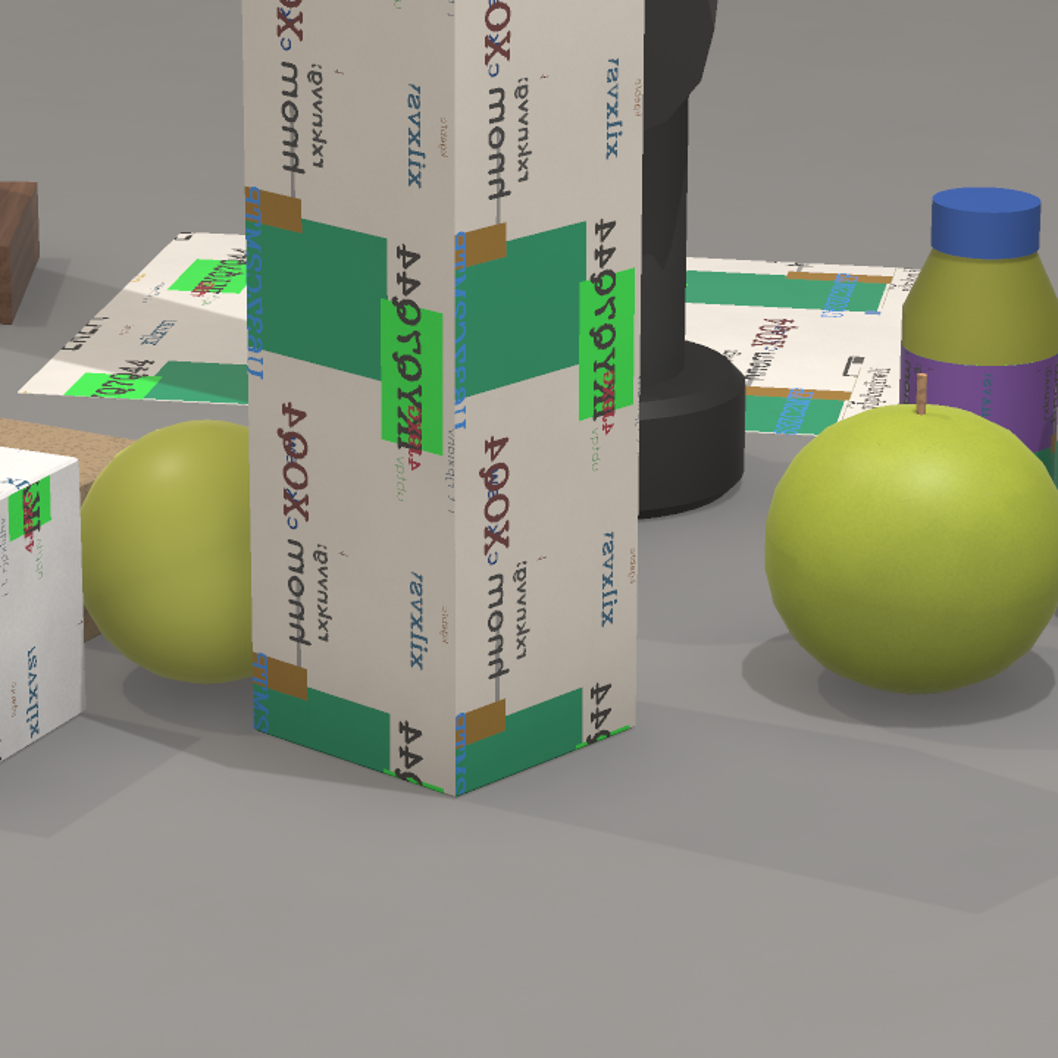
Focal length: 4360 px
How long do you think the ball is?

About 62 millimetres, I think.

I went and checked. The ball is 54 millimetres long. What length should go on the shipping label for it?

That's given as 54 millimetres.

